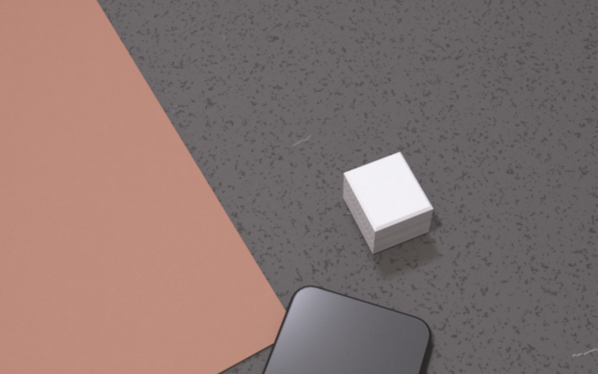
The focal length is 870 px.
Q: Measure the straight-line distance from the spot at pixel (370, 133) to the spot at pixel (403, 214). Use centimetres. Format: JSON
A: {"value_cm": 7.2}
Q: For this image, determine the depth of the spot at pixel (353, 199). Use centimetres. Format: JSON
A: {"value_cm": 43.5}
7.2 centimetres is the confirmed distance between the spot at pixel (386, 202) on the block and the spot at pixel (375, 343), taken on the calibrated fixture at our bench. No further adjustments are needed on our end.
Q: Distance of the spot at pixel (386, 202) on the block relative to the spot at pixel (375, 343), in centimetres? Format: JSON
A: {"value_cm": 7.2}
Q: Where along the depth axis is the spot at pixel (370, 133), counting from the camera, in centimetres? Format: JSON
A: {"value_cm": 50.5}
